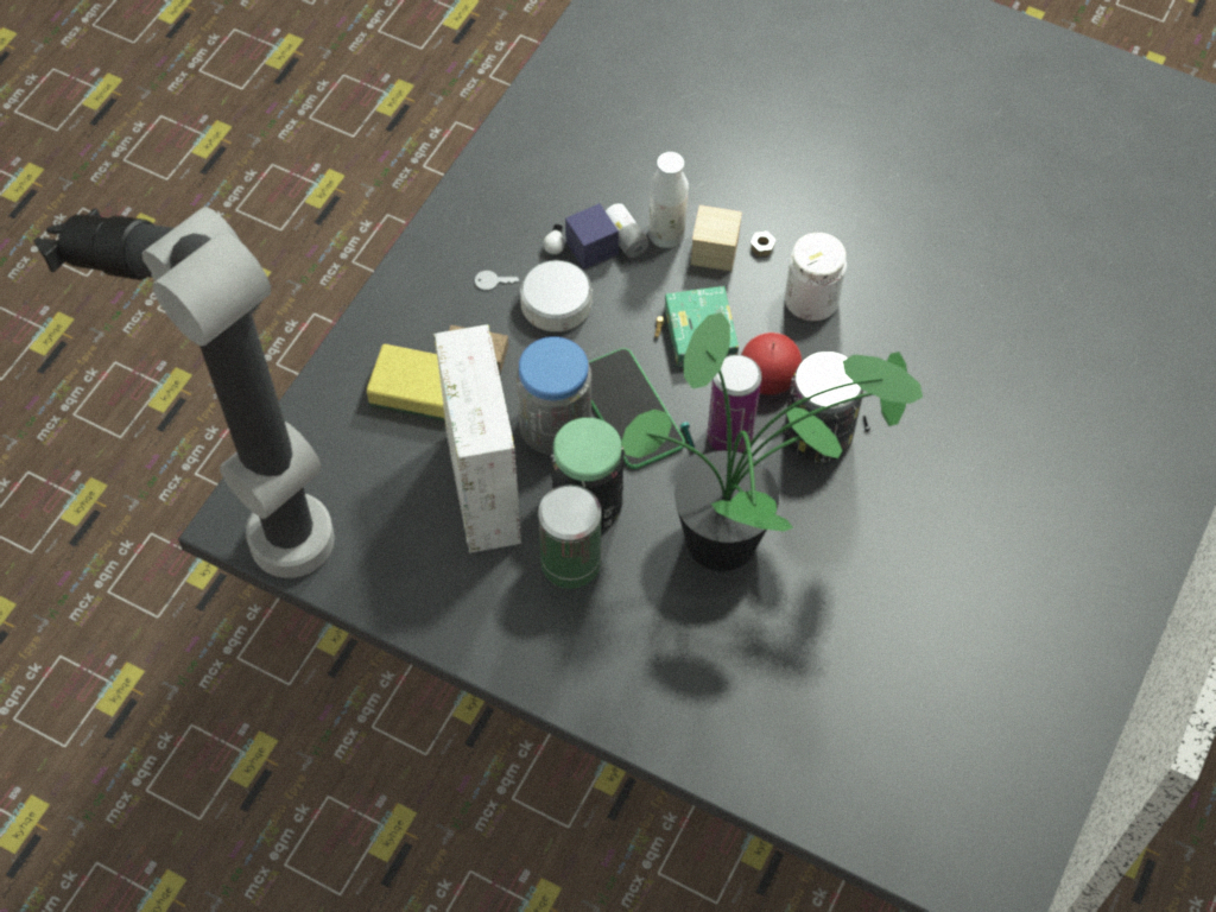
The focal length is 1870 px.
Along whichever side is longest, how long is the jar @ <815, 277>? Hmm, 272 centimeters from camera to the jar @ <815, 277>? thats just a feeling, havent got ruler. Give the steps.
Depth ≈ 220.3 cm
Edge pixels: (809, 320), (822, 234)
Span in the image = sqrt((822 - 809)^2 + (320 - 234)^2) = 87 px
Real span = depth * span in the image / focal length = 220.3 * 87 / 1870 = 10.2 cm
